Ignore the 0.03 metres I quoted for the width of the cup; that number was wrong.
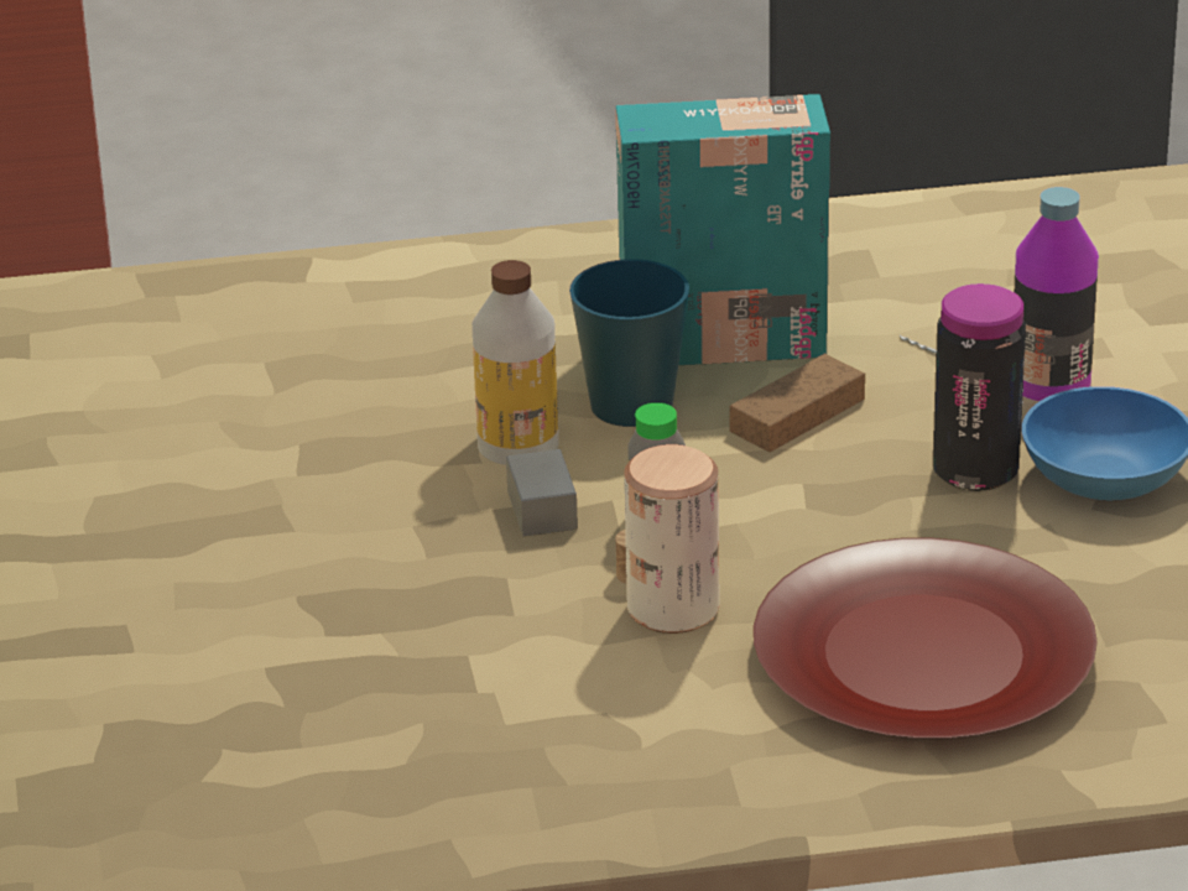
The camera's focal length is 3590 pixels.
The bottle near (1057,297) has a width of 0.06 metres.
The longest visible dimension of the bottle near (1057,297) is 0.17 metres.
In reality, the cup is 0.08 metres wide.
